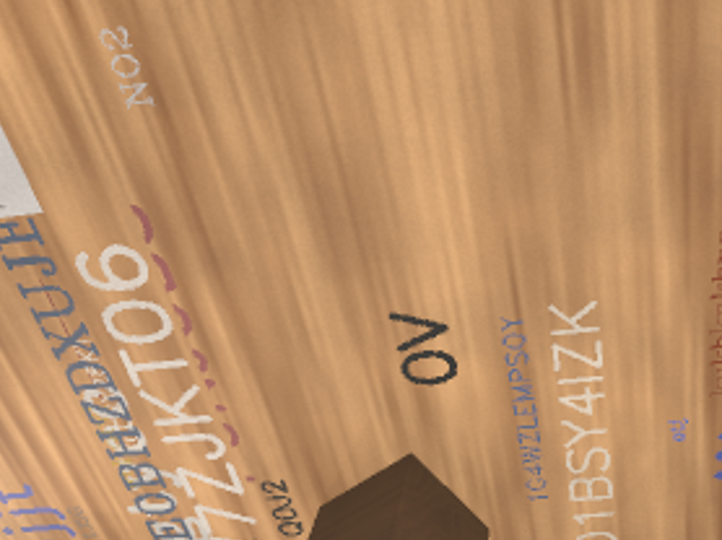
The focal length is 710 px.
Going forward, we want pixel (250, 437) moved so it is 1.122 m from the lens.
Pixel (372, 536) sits 0.193 m from the camera.
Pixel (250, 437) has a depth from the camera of 0.227 m.
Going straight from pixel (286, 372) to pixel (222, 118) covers 0.072 m.
